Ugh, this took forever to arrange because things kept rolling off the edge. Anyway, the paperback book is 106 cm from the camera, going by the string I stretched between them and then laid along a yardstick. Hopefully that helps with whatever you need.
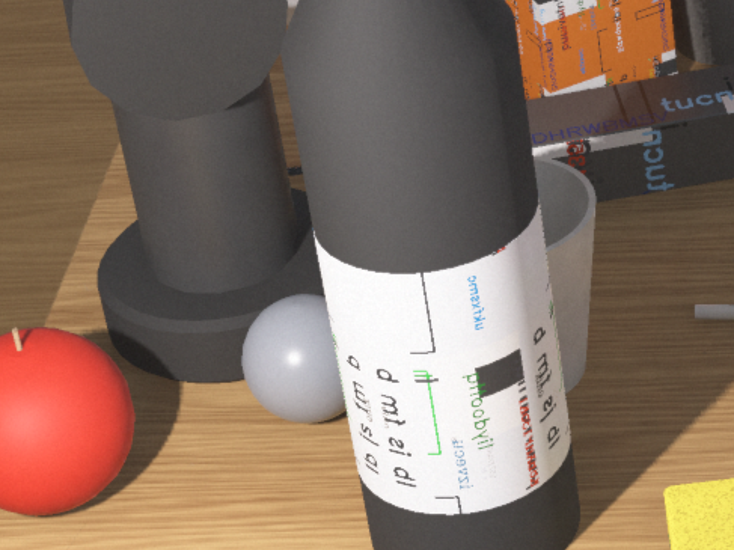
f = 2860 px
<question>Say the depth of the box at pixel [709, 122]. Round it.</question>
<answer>136 cm.</answer>
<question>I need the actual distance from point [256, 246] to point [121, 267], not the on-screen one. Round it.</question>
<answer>7 cm.</answer>
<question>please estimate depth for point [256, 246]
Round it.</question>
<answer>129 cm.</answer>
